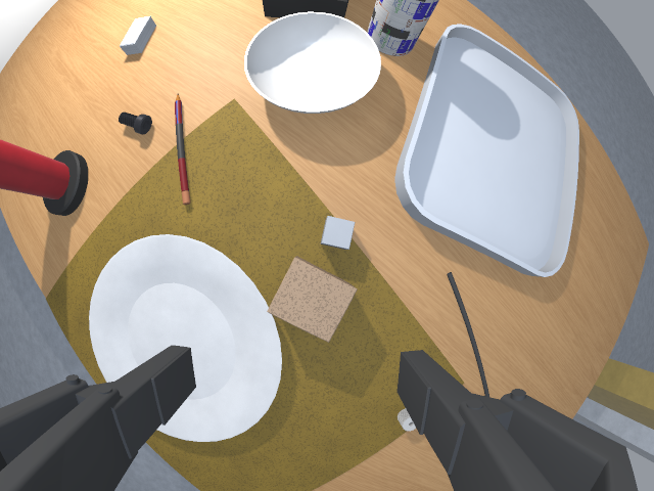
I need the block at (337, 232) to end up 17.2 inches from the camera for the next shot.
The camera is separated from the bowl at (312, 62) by 11.7 inches.
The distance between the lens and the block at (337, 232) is 10.6 inches.
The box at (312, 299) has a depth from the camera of 9.5 inches.
